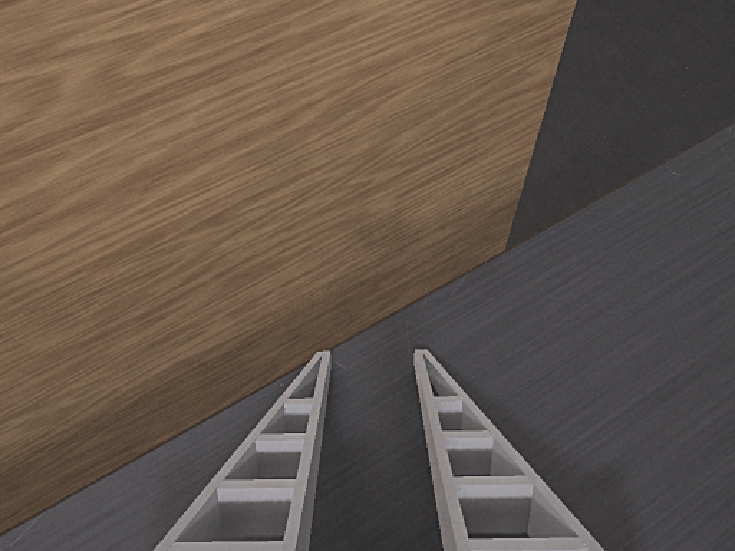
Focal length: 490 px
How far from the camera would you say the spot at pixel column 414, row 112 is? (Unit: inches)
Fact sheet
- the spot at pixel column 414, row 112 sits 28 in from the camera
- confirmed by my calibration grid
28 in

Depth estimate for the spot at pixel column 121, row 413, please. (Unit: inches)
35.2 in

